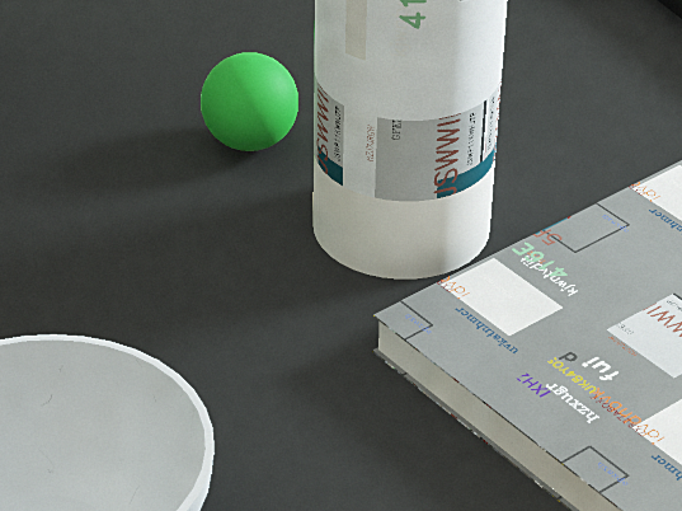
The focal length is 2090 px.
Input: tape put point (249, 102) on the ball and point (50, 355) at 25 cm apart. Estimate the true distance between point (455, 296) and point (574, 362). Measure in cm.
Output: 7.6 centimetres.
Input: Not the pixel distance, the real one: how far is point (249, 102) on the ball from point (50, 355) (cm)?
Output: 25 centimetres.
